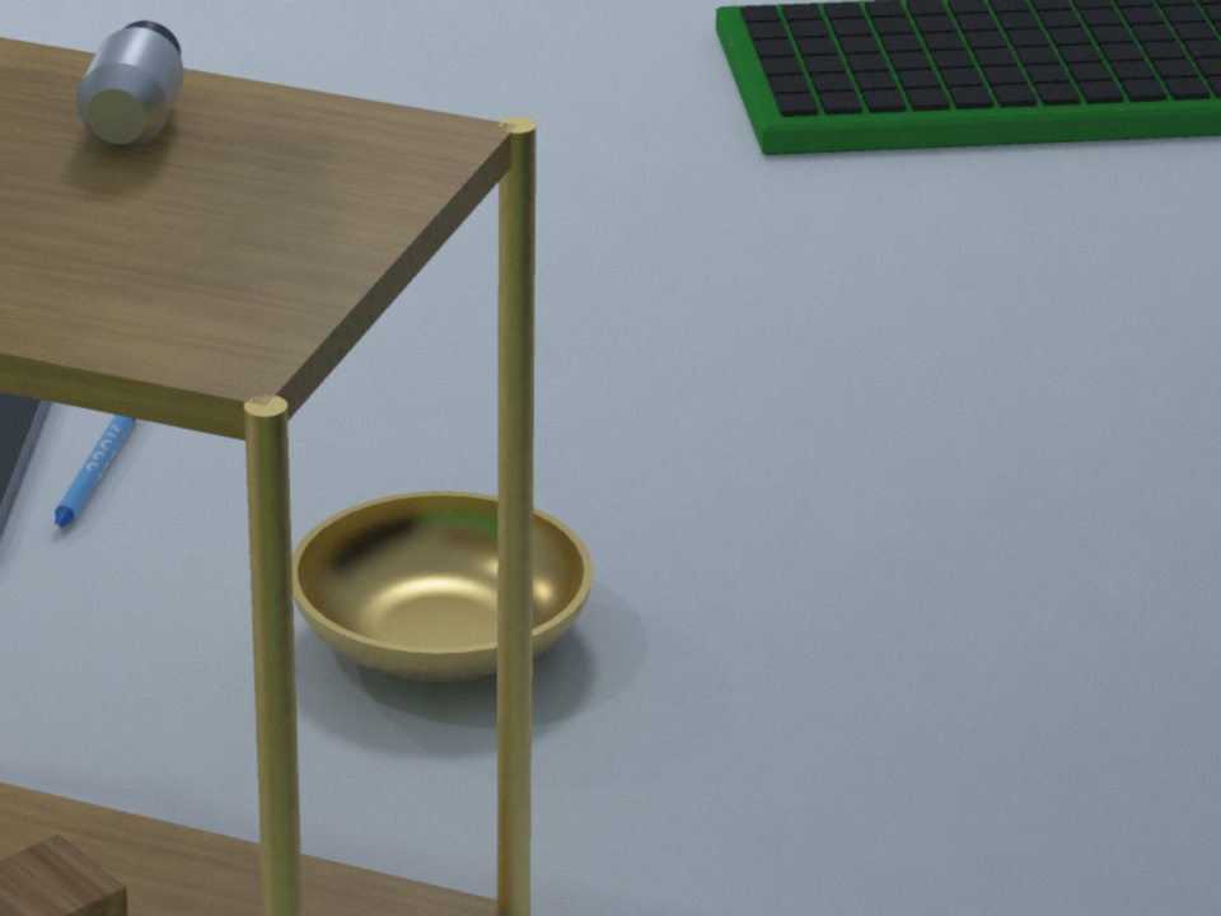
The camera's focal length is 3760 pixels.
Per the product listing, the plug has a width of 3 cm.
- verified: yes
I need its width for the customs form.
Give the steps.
Real size ~ 3.0 cm, as given
Answer: 3.0 cm
